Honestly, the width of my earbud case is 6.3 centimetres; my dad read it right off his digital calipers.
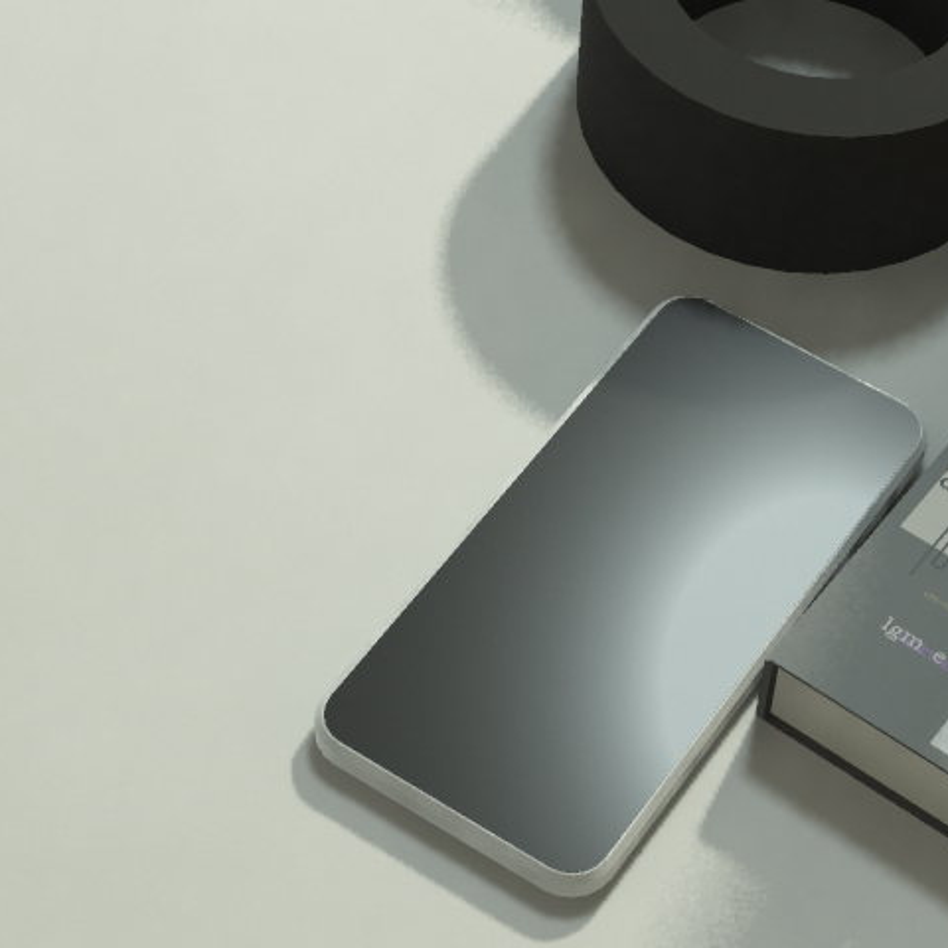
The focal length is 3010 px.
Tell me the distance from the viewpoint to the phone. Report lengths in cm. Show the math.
Physical size ≈ 7.3 cm
Edges: (498, 492), (754, 684)
Apparent size = √((754 - 498)² + (684 - 492)²) = 320 px
Distance from the camera = focal length · physical size / apparent size = 3010 · 7.3 / 320 = 68.7 cm
